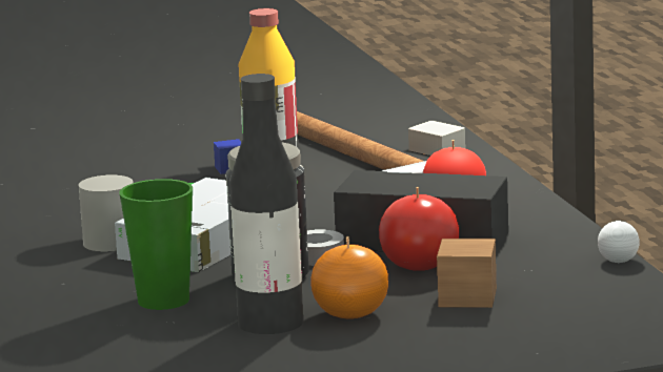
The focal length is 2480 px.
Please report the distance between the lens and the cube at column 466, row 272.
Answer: about 7.4 feet
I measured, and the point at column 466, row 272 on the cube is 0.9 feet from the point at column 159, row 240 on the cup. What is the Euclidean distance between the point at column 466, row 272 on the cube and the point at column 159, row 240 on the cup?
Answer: 0.9 feet
